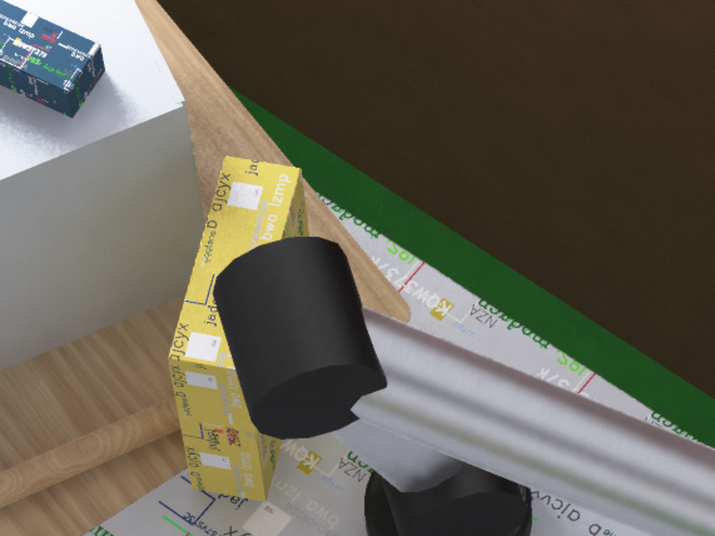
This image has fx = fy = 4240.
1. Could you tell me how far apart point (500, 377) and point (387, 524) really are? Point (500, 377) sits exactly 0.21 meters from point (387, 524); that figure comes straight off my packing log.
From what you told me, 0.21 meters.
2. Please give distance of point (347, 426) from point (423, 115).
I get 0.8 meters.
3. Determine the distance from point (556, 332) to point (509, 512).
Straight line: 0.74 meters.
